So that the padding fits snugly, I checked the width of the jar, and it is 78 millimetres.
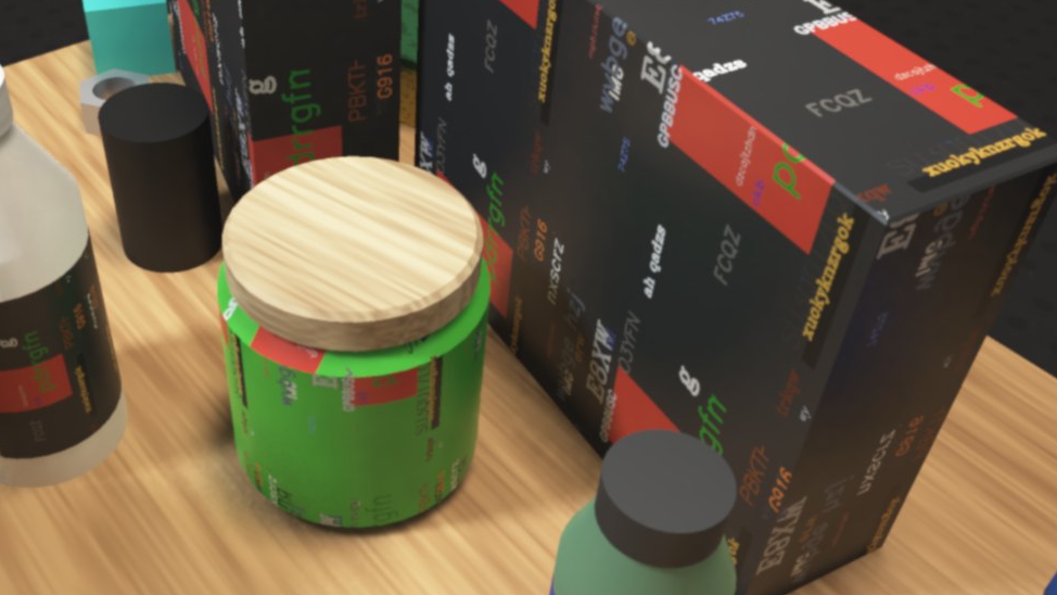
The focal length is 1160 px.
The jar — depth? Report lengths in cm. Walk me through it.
Actual size ≈ 7.8 cm (as stated)
Endpoints: (223, 342), (485, 342)
Apparent size = 485 - 223 = 262 px
Distance from the camera = focal length × actual size / apparent size = 1160 × 7.8 / 262 = 34.5 cm
